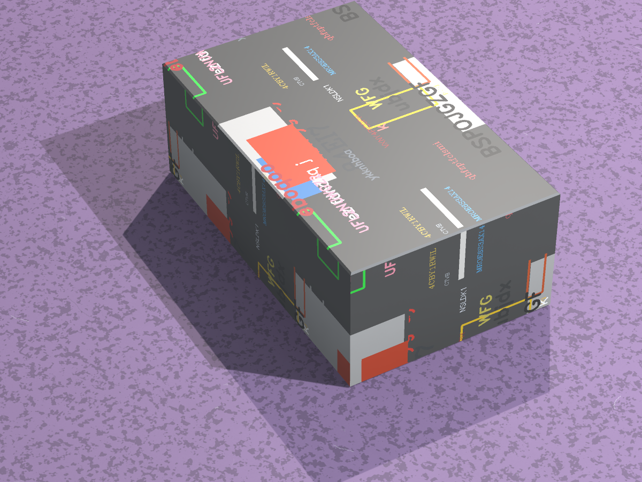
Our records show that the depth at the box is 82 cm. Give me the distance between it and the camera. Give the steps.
Depth ≈ 82.0 cm, as given
No estimate is needed, so the answer is 82.0 cm.
